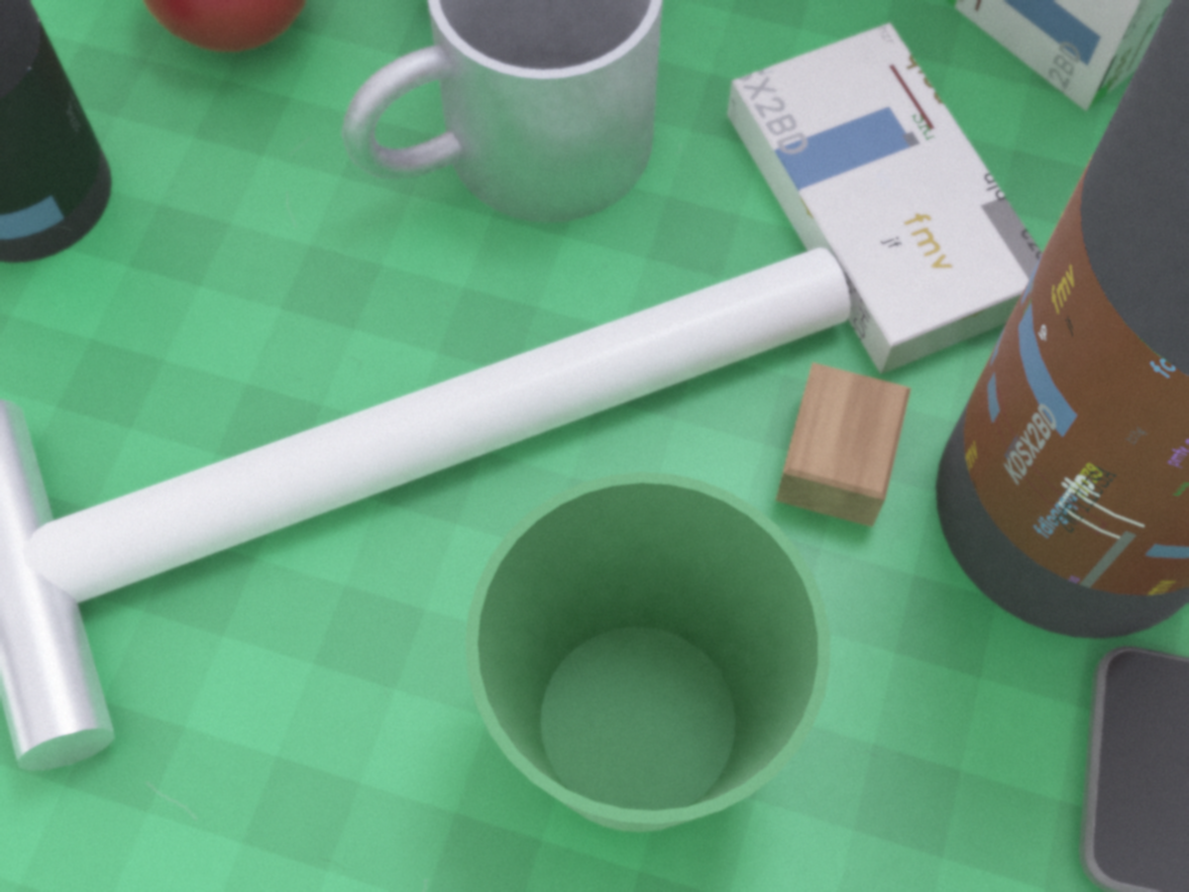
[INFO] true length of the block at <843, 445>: 44 millimetres
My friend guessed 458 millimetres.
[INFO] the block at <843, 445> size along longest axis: 44 millimetres
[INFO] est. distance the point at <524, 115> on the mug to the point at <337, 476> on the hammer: 123 millimetres
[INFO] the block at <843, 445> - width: 31 millimetres
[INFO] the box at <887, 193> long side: 114 millimetres
